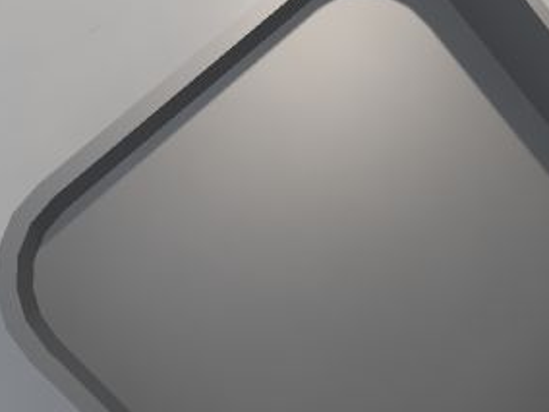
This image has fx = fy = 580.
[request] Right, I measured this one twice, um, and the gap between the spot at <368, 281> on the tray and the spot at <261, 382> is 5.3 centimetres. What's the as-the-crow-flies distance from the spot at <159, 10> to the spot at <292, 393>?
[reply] approximately 14.1 centimetres
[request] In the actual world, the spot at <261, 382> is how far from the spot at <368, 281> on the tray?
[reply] 5.3 centimetres
